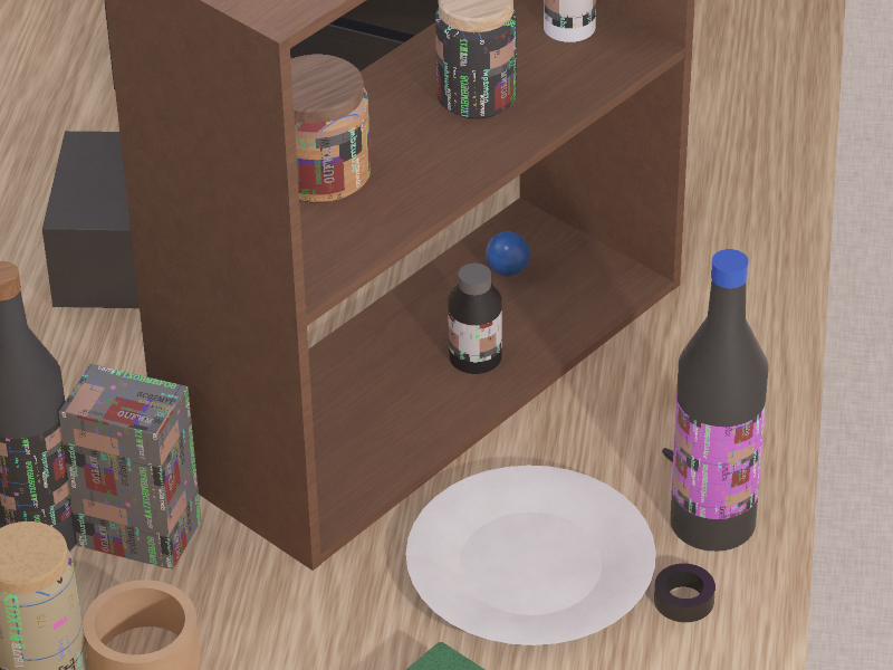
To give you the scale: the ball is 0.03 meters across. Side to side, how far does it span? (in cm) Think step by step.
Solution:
Actual size = 3.0 cm (from the question)
So the width is 3.0 cm.
